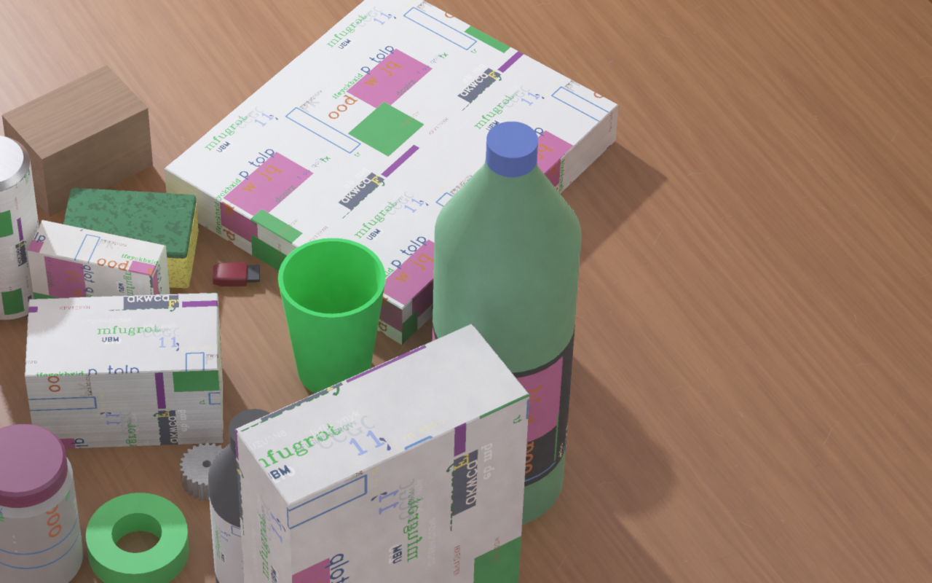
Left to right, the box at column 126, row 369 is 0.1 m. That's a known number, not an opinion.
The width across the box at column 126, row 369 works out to 0.1 m.
